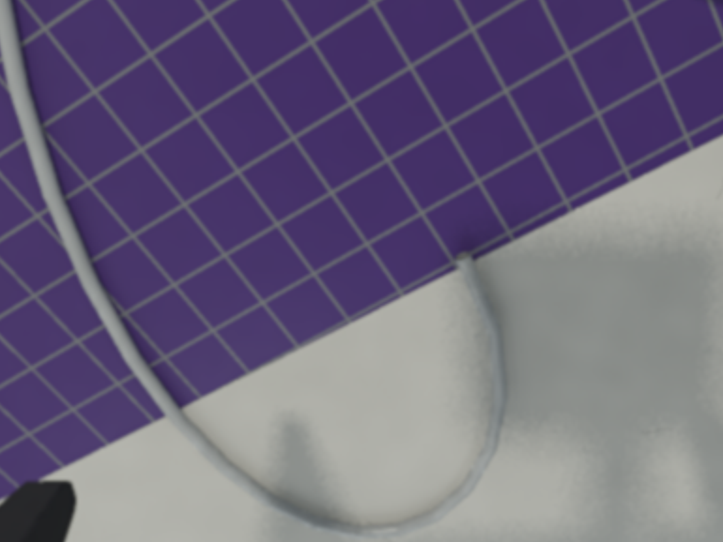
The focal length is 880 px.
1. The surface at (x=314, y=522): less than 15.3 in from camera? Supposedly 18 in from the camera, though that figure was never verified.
yes
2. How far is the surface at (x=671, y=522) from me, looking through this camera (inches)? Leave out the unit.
10.3
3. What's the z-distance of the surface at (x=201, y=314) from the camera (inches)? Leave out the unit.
9.2
